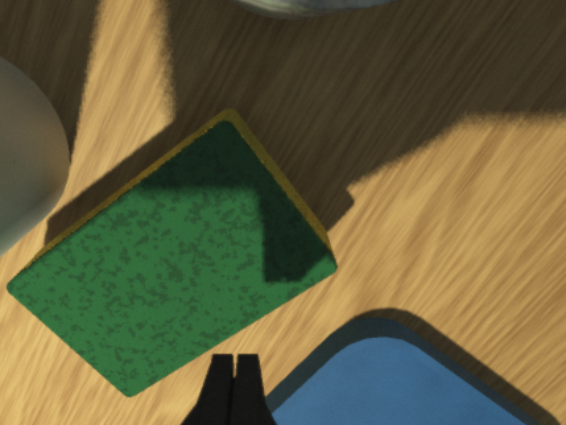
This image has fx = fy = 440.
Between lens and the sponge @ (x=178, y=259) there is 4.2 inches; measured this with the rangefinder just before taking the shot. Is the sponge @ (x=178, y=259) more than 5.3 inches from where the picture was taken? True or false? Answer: False
